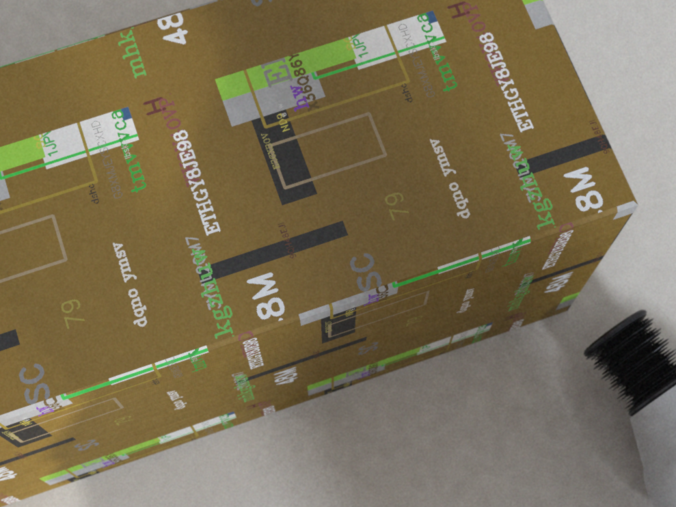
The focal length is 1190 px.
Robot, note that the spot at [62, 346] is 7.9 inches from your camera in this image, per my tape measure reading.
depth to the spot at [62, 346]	7.9 inches
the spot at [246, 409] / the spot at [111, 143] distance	2.8 inches
